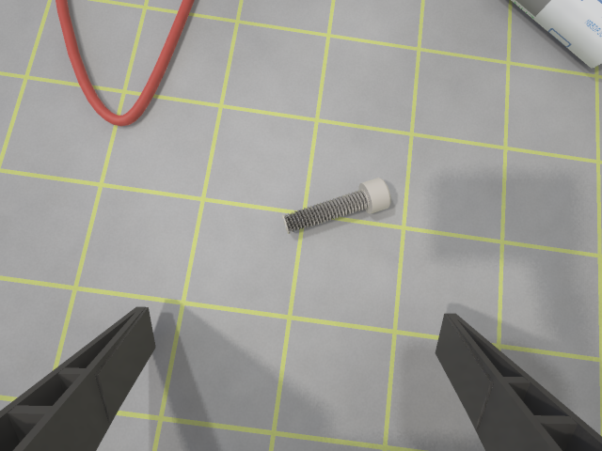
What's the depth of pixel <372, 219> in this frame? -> That's 12.6 cm.
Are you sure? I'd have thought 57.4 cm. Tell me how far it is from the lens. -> That's 12.6 cm.
